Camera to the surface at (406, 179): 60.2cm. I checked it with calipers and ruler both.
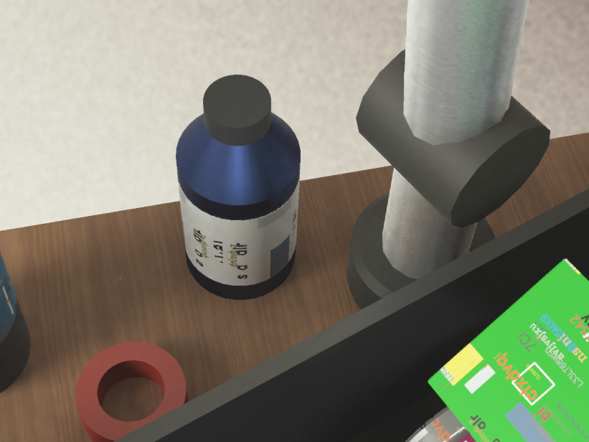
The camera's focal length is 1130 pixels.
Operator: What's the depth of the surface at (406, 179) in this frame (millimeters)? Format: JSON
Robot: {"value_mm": 602}
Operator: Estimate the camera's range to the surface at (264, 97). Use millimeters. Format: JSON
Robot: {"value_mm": 610}
